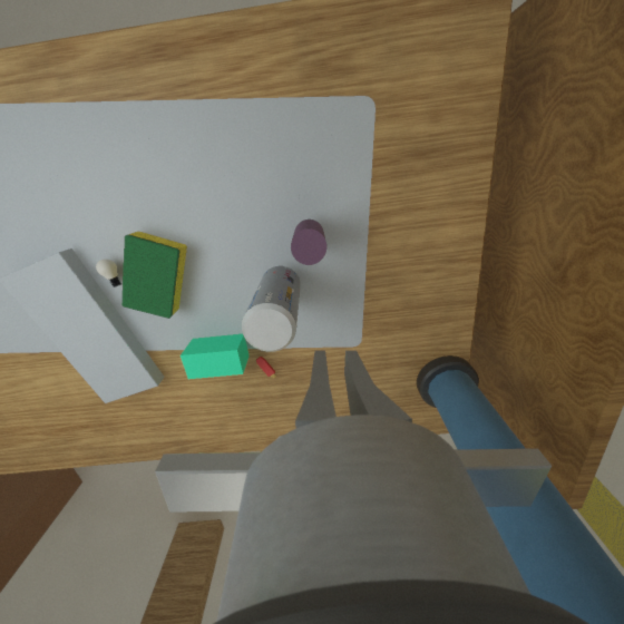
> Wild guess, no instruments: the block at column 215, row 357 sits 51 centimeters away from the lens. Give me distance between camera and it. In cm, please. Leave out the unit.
40.1
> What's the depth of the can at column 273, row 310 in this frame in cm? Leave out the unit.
27.5
